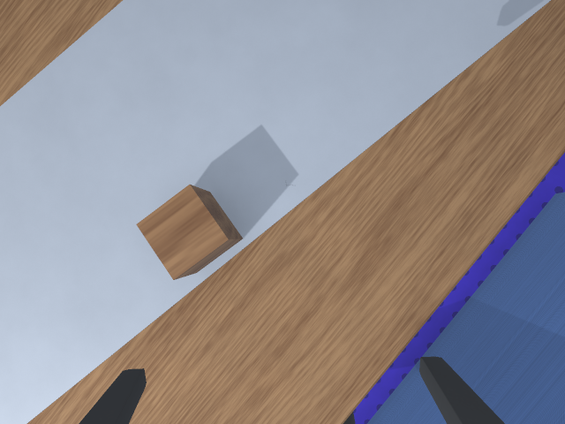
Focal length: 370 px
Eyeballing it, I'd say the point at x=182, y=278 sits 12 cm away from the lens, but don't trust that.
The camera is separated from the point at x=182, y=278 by 28.1 cm.
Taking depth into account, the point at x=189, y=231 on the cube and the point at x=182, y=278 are 6.1 cm apart.
